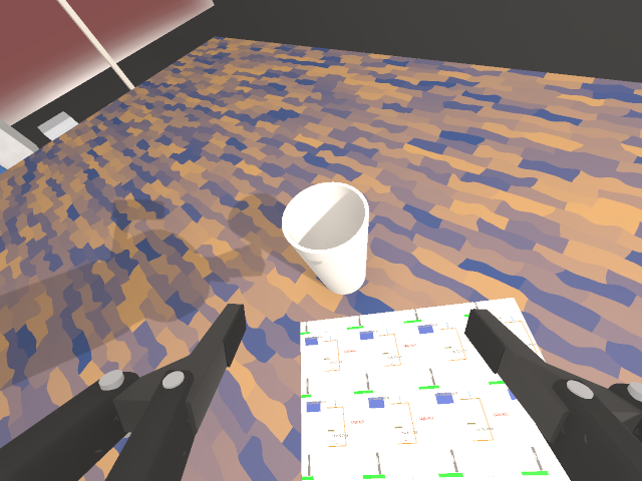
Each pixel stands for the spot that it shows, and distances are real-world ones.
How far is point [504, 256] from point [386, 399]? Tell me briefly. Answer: Looks like 18.5 cm.
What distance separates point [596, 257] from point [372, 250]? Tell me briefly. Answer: Roughly 21.1 cm in a straight line.
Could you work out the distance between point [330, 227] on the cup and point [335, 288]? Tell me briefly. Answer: Roughly 6.2 cm.
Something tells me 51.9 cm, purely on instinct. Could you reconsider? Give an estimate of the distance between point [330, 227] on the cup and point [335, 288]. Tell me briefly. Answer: It's about 6.2 cm.
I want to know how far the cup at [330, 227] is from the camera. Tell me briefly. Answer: About 26.2 cm from the camera.
